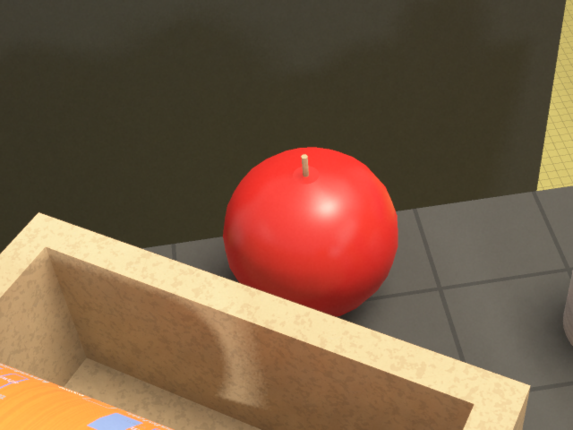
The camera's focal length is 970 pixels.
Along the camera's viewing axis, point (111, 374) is 418 mm out.
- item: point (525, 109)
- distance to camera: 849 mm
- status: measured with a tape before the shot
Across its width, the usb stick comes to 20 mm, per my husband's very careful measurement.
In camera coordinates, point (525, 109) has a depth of 849 mm.
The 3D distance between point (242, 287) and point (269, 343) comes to 23 mm.
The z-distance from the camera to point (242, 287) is 352 mm.
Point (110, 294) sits 375 mm from the camera.
